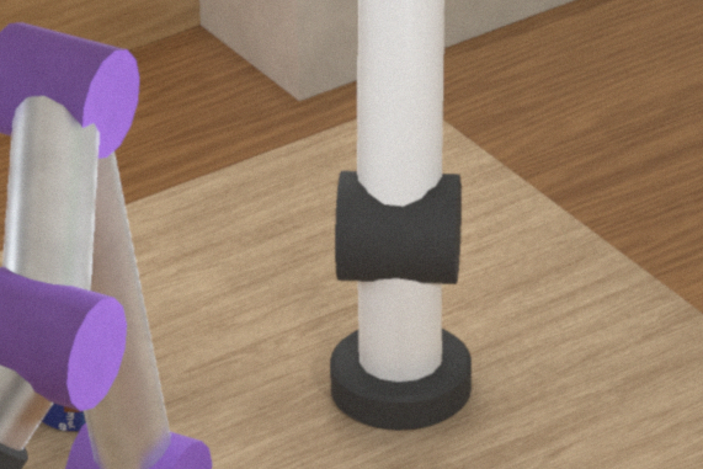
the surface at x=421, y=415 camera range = 3.59 m
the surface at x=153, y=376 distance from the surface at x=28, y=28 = 0.32 m
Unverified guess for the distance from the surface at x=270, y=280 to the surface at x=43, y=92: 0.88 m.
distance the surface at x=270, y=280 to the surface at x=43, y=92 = 0.82 m
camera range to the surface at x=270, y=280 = 3.79 m
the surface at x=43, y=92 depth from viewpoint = 2.99 m
